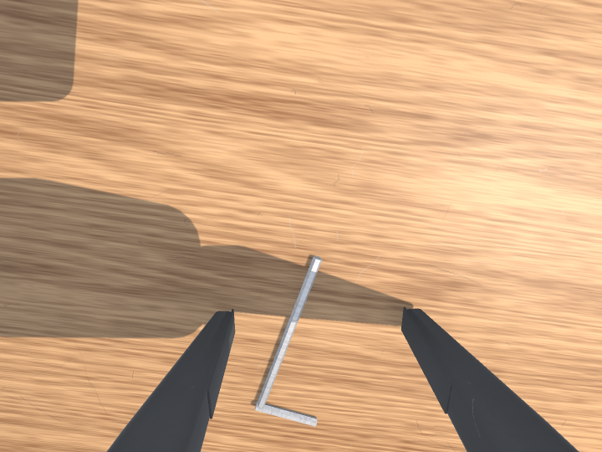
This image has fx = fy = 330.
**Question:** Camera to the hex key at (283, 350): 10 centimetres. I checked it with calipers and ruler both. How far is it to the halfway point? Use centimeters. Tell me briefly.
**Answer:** That would be 5 centimetres.

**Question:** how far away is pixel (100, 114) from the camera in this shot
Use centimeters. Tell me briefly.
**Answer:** The range from the camera to pixel (100, 114) is 8.2 centimetres.

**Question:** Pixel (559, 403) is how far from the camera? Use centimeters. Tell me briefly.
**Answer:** The depth of pixel (559, 403) is 10.9 centimetres.

